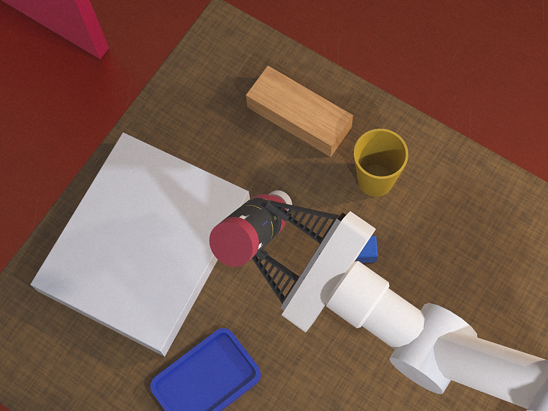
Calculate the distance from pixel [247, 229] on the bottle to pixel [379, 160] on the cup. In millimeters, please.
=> Roughly 351 millimetres.
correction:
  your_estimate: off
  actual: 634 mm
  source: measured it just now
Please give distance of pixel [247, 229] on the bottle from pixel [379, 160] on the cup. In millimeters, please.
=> 634 millimetres.
